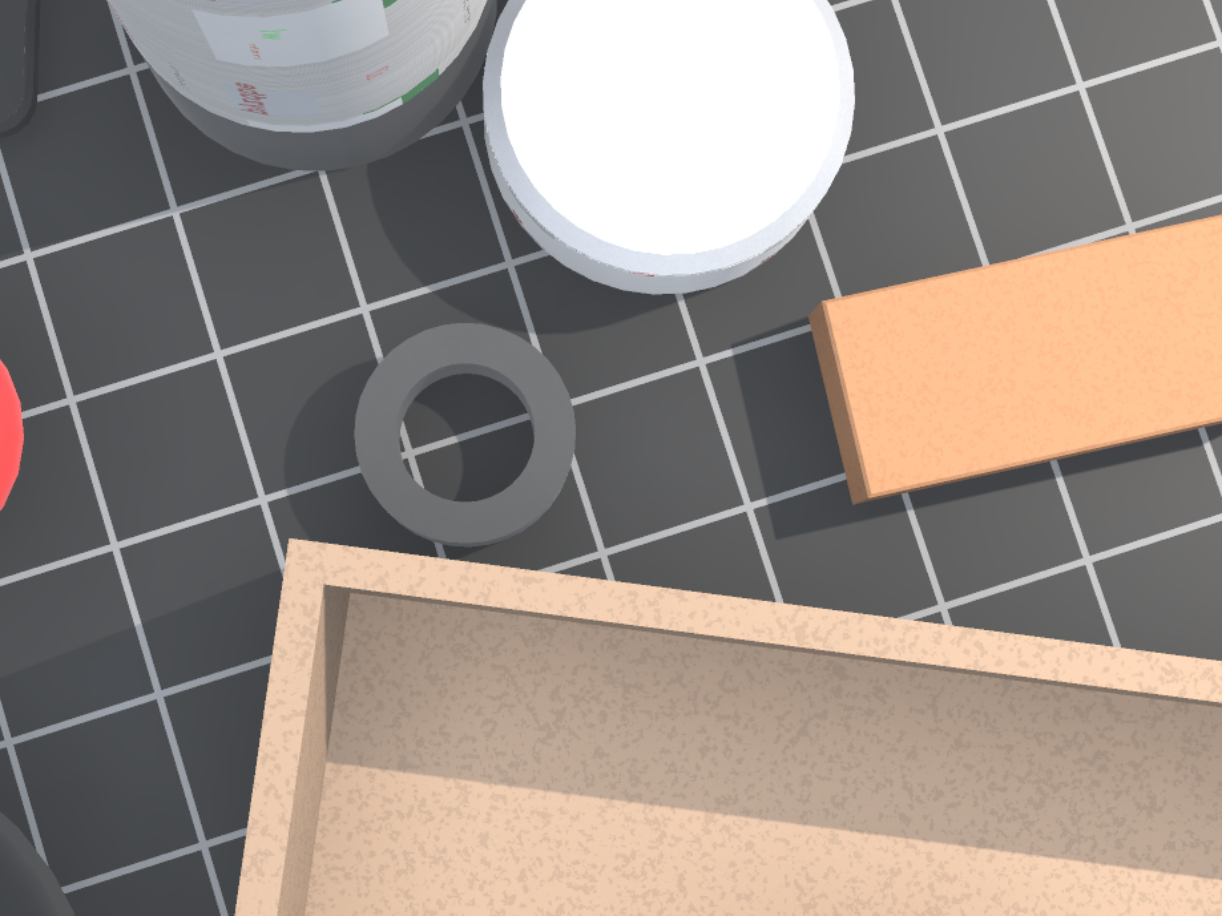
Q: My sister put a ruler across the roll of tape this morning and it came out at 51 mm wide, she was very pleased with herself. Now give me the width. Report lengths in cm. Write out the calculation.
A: Physical size ≈ 5.1 cm (from the question)
No estimate is needed, so the answer is 5.1 cm.
